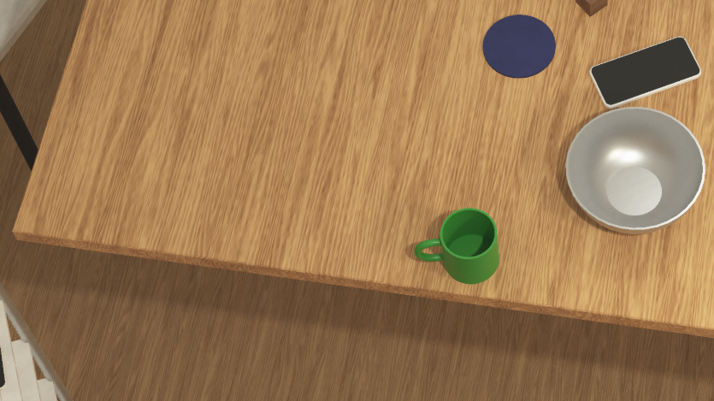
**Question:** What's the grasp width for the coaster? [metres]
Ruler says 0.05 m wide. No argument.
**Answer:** 0.05

